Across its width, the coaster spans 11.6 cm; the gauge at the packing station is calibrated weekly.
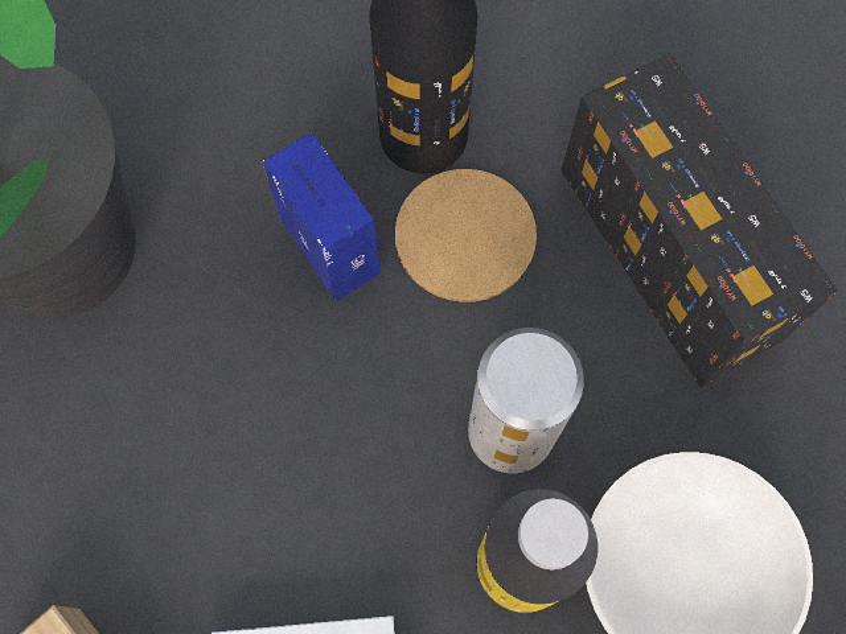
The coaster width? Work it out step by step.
Actual span = 11.6 cm (given)
Answer: 11.6 cm
